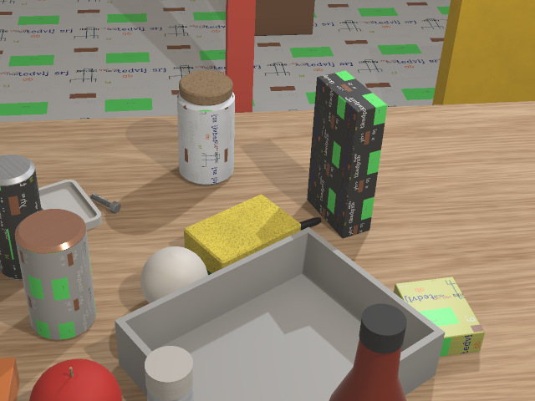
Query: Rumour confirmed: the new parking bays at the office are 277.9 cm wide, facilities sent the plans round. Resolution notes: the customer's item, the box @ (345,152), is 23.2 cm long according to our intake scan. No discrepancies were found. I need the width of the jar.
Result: 8.4 cm
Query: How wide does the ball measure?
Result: 8 cm
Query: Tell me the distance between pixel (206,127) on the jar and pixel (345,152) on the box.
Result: 22.8 cm
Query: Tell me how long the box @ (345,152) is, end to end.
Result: 23.2 cm
